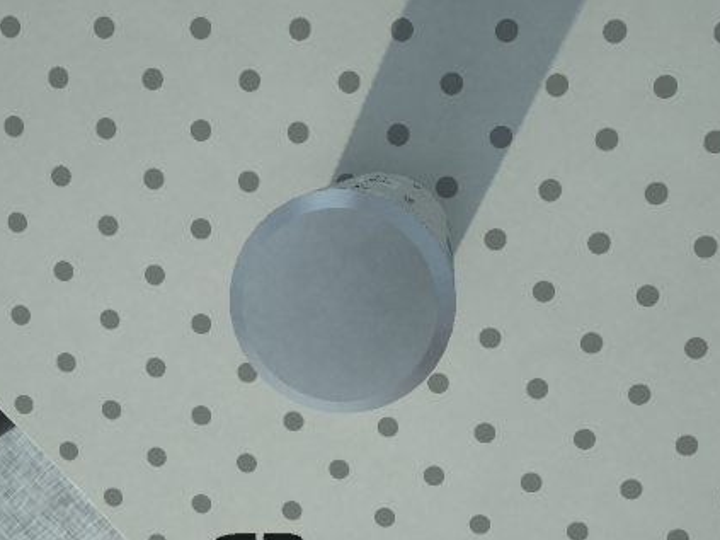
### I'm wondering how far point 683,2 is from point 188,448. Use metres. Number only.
0.247

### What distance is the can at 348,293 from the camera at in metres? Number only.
0.201

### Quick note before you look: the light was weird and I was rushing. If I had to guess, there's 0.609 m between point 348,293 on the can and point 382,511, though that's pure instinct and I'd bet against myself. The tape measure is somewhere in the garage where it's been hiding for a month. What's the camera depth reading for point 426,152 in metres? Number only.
0.328

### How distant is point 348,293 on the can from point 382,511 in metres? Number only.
0.173

